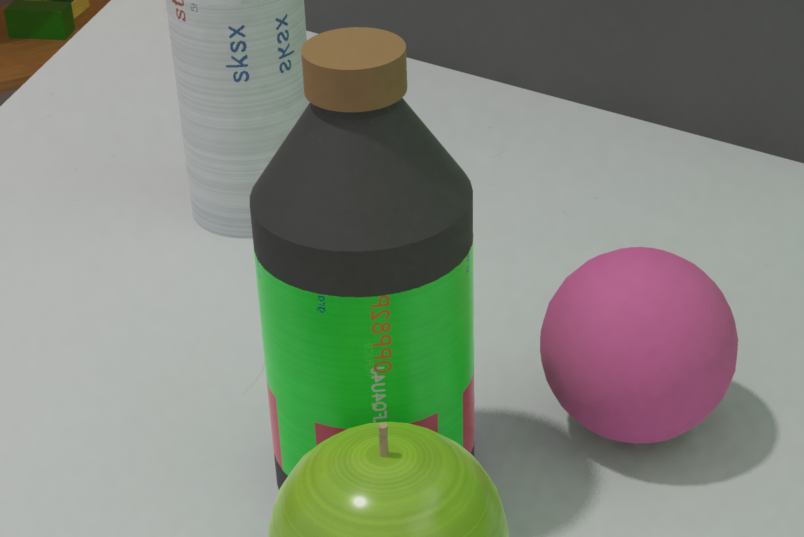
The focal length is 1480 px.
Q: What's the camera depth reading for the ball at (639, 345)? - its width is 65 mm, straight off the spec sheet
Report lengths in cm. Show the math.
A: Physical span = 6.5 cm (your figure)
Opposite edges: (540, 345), (737, 345)
Apparent span = 737 - 540 = 197 px
Depth = focal length × physical span / apparent span = 1480 × 6.5 / 197 = 48.8 cm
